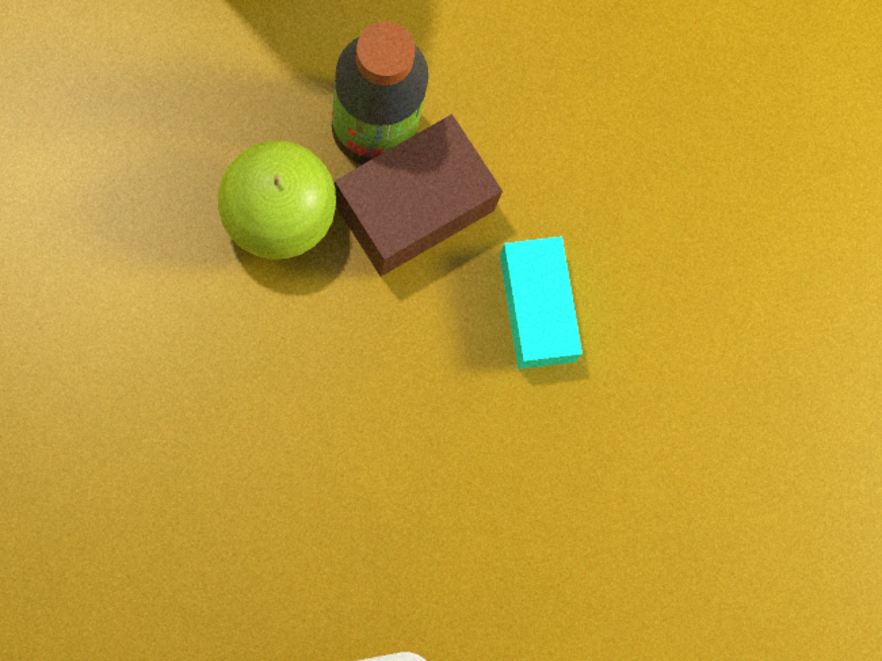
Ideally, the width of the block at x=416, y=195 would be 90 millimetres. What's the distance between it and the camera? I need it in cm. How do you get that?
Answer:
True size: about 5.7 cm
Edges: (390, 149), (442, 238)
Apparent size = sqrt((442 - 390)^2 + (238 - 149)^2) = 103 px
Focal length: about 1580 px
Depth = focal length * true size / apparent size = 1580 * 5.7 / 103 = 87.4 cm
